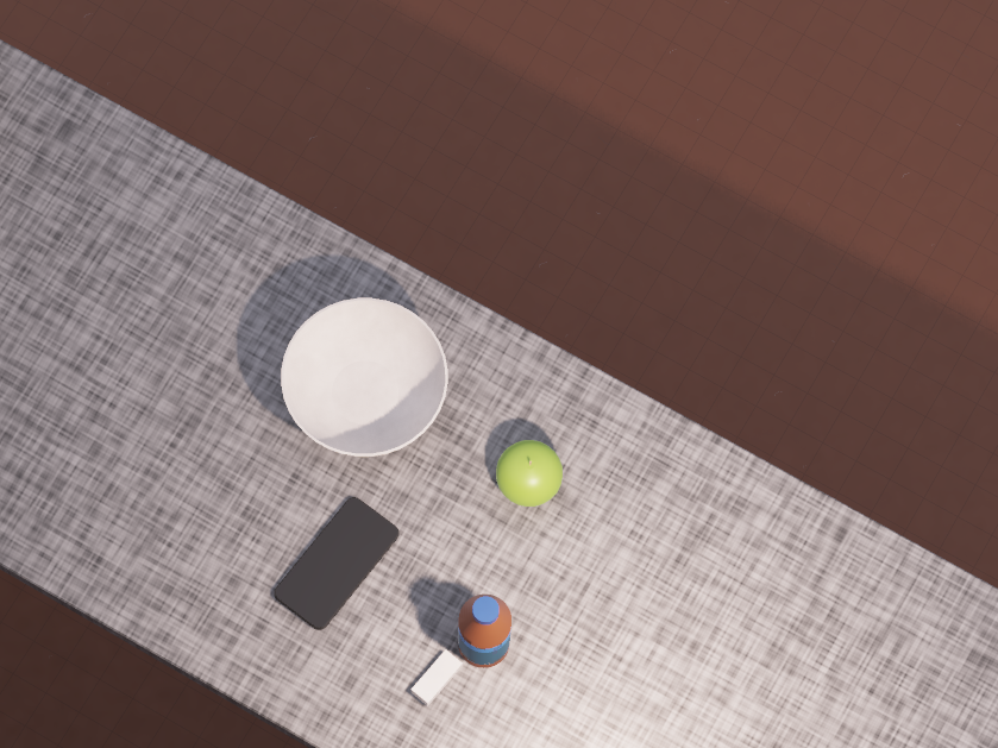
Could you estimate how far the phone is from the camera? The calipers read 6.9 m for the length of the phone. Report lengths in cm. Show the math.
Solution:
6.9 m can't be right, so I'll go by the picture.
True size ≈ 15.5 cm
Edges: (295, 614), (378, 512)
Size in pixels = √((378 − 295)² + (614 − 512)²) = 132 px
Focal length ≈ 3620 px
Depth = focal length × true size ÷ size in pixels = 3620 × 15.5 ÷ 132 = 425.1 cm
